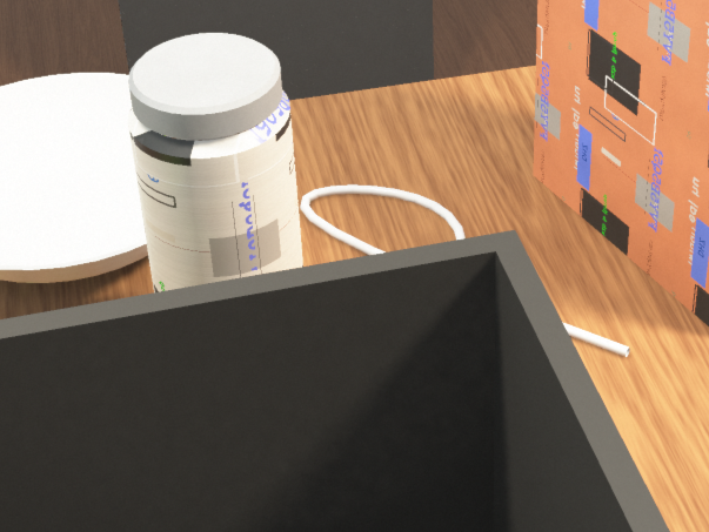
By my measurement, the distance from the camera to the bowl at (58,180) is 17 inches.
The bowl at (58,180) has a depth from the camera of 17 inches.
